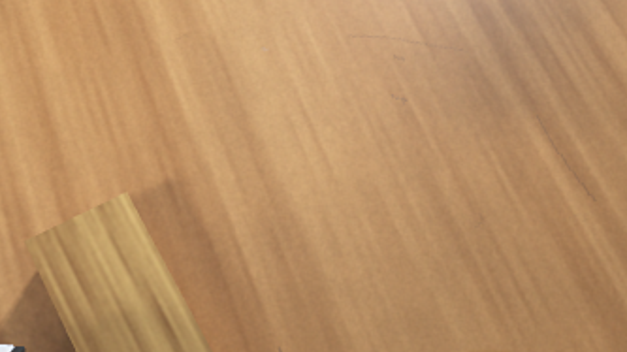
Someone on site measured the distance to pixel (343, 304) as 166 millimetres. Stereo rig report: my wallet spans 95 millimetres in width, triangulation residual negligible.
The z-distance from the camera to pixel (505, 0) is 214 millimetres.
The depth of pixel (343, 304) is 166 millimetres.
